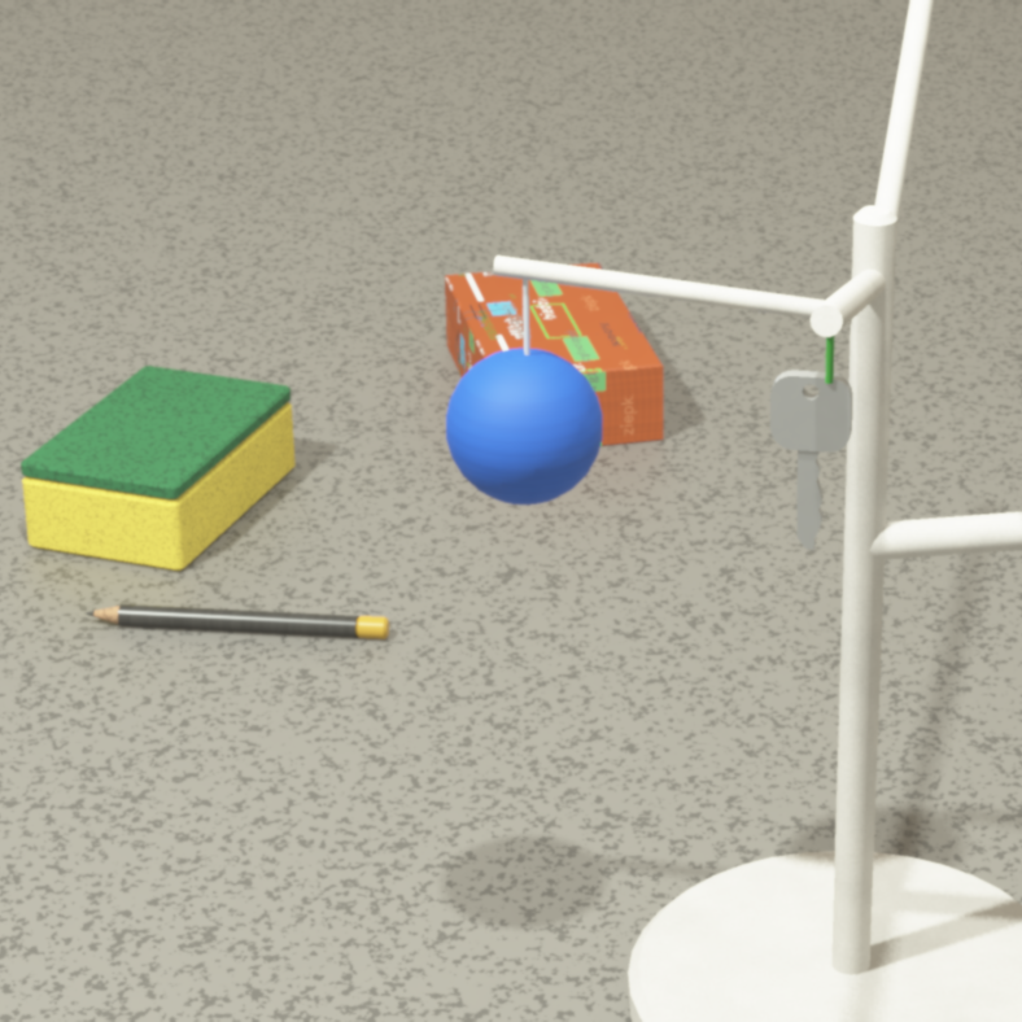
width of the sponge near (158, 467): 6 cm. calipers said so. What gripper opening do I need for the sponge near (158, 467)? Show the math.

Real size ≈ 6.0 cm (given)
Answer: 6.0 cm
